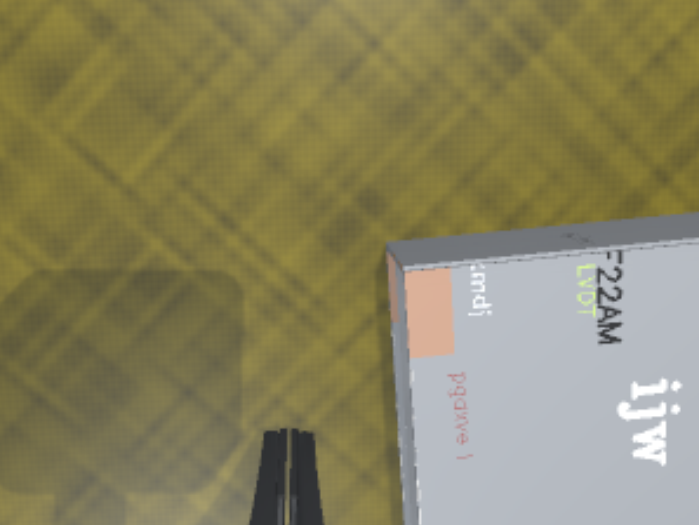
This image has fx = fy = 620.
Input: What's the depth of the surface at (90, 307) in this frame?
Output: 0.163 m
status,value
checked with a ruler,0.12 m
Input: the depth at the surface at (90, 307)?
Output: 0.12 m
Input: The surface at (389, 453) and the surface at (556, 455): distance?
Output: 0.033 m
